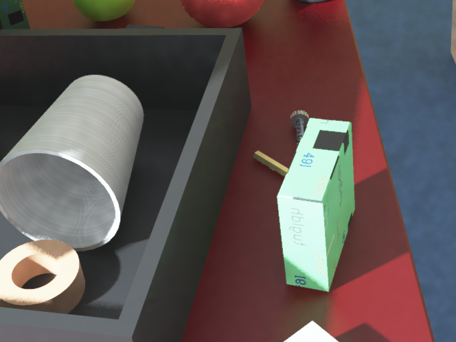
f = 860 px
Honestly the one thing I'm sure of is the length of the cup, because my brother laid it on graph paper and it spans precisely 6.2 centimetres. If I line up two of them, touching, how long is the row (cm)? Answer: 12.4 cm
